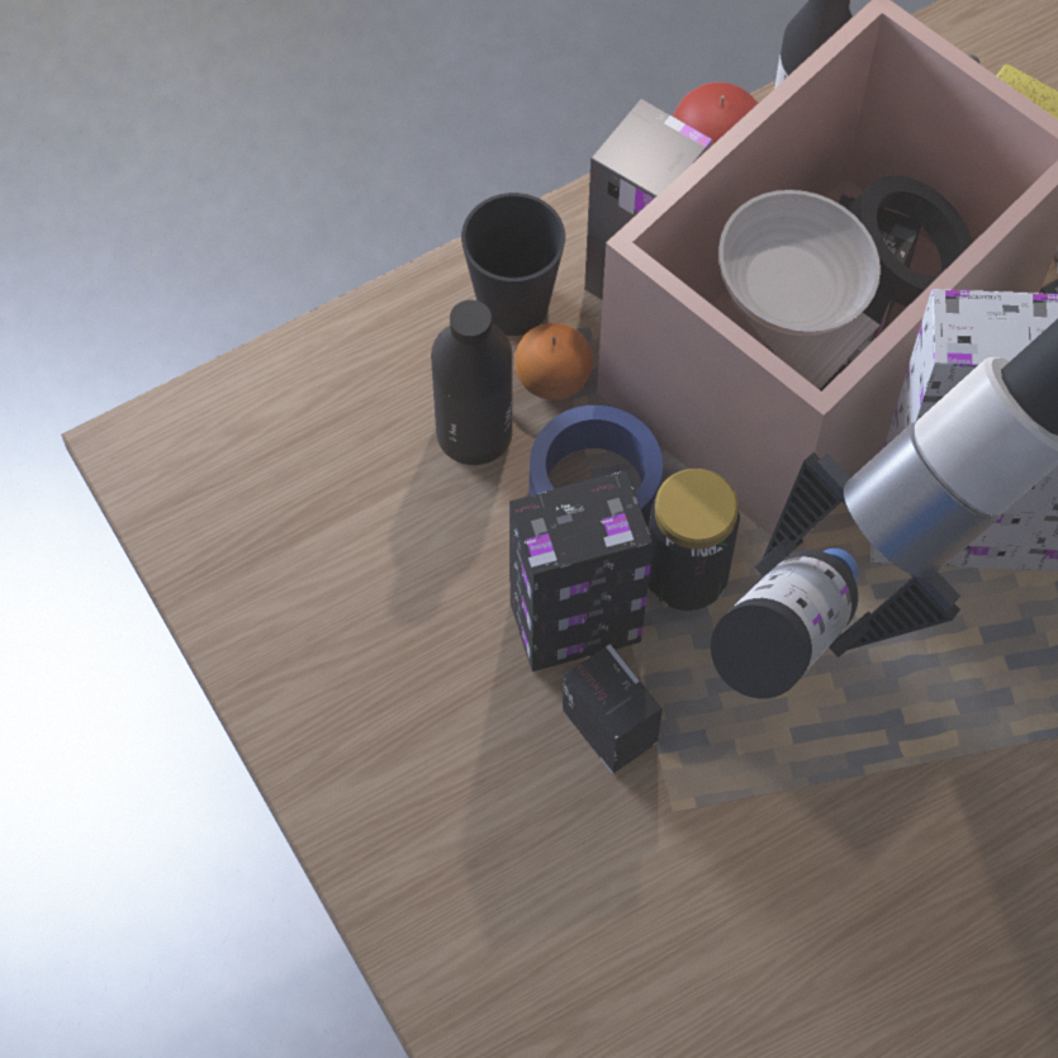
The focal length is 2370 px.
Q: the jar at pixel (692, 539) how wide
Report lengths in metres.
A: 0.06
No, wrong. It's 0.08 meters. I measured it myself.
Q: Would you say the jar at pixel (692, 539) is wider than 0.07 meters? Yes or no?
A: yes
